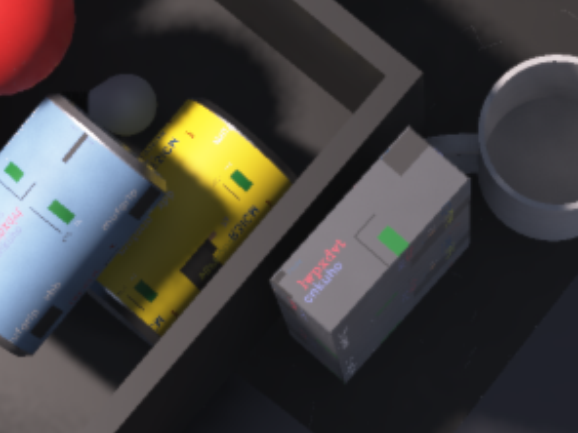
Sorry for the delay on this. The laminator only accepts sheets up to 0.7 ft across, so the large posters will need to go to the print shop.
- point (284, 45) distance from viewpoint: 5.2 ft
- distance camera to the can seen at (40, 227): 4.8 ft
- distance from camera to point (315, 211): 4.8 ft
